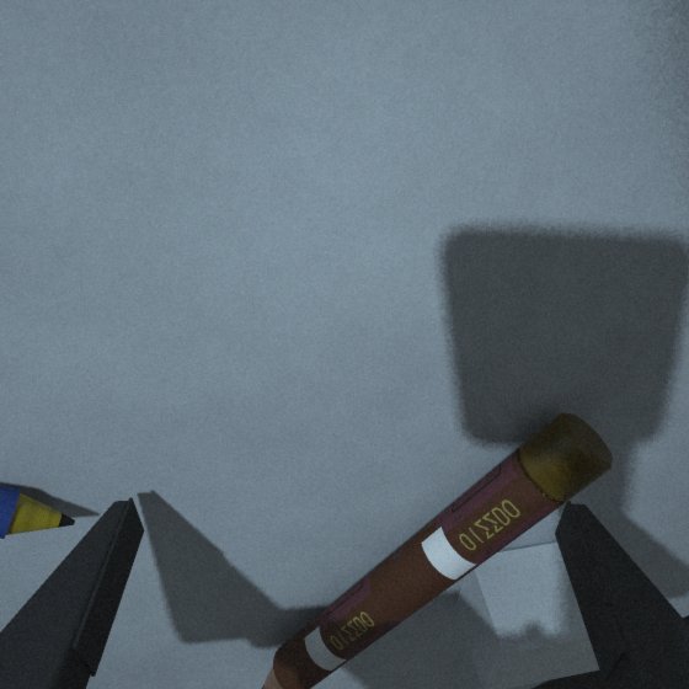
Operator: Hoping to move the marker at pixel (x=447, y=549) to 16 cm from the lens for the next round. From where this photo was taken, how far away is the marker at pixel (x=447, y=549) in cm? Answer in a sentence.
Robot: The marker at pixel (x=447, y=549) has a depth from the camera of 13.6cm.
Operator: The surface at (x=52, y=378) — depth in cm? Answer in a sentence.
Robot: Seen from the camera, the surface at (x=52, y=378) lies at a depth of 9.7cm.
